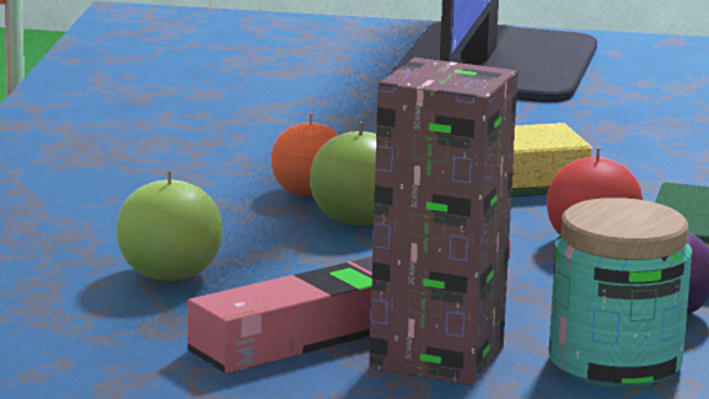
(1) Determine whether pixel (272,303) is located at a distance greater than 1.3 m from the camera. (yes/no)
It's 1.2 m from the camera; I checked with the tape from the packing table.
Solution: no
